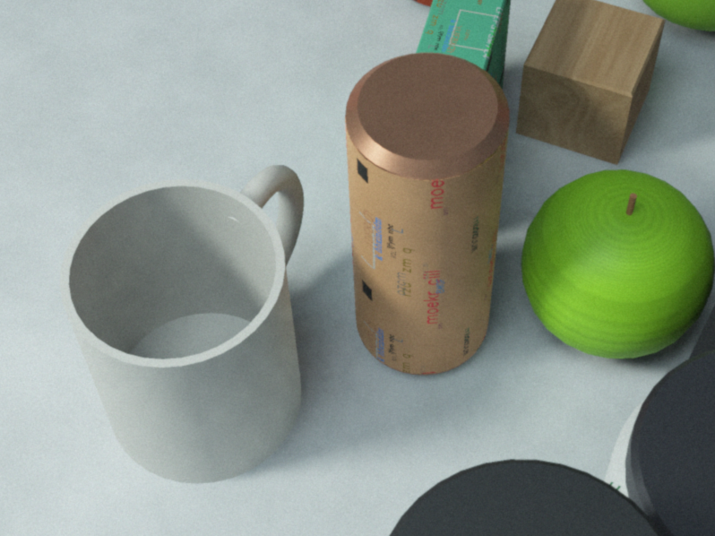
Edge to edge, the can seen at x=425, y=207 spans 5.1 cm.
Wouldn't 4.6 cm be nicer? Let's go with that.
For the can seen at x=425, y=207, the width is 5.1 cm.
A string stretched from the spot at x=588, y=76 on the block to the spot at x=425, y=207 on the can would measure 15.1 cm.
